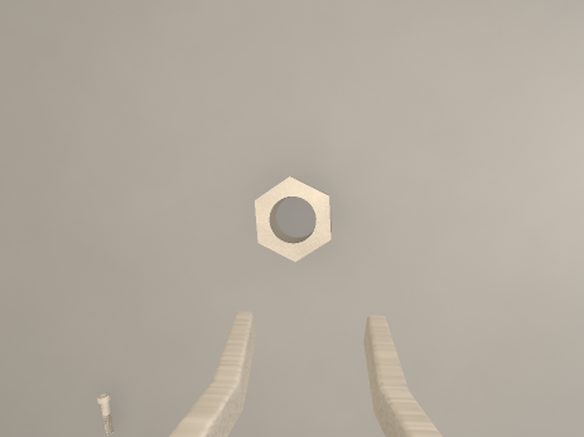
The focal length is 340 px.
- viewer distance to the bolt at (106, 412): 22.1 centimeters.
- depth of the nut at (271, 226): 18.3 centimeters.
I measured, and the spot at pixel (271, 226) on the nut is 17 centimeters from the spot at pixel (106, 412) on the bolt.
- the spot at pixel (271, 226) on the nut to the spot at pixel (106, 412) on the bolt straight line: 17 centimeters.
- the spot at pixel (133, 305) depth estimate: 21.3 centimeters.
